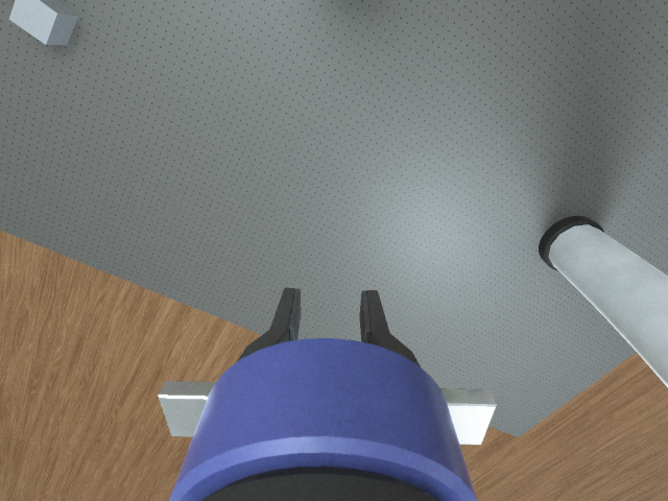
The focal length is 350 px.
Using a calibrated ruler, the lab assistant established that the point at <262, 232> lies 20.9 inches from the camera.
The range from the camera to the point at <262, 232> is 20.9 inches.
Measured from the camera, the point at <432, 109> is 17.7 inches away.
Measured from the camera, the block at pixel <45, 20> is 14.3 inches away.
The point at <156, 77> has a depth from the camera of 16.7 inches.
